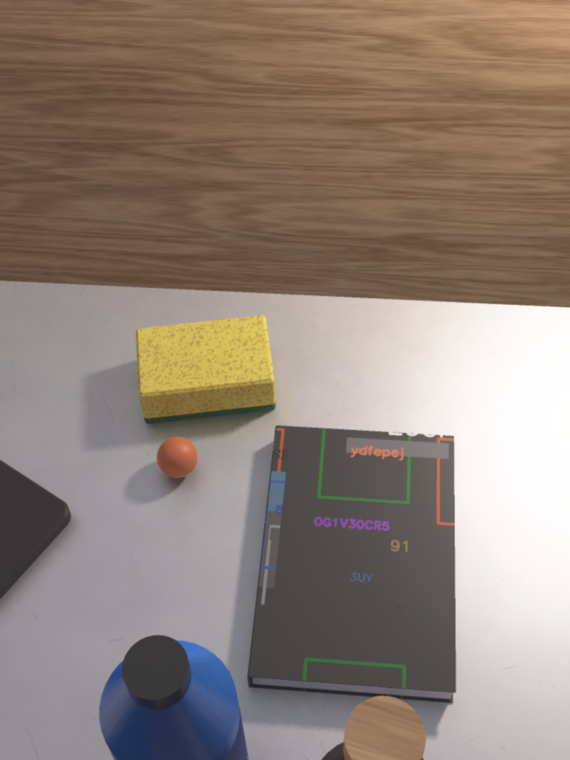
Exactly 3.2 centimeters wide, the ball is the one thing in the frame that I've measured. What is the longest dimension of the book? around 21.2 centimeters
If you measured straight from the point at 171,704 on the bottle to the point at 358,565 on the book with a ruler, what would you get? around 25.5 centimeters
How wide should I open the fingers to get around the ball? 3.2 centimeters
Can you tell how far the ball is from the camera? around 83.9 centimeters
